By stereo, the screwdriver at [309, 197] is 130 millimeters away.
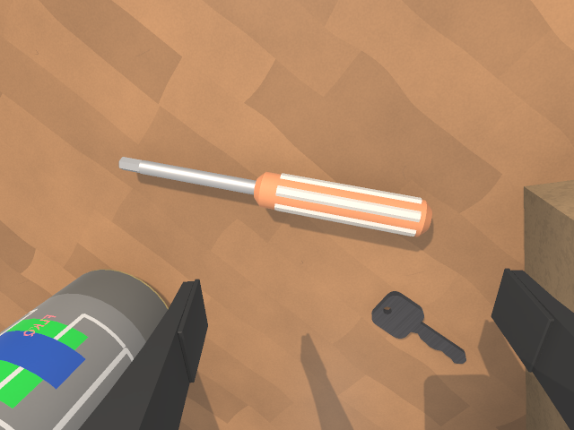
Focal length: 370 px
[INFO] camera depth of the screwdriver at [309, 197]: 130 millimeters
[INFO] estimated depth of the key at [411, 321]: 151 millimeters
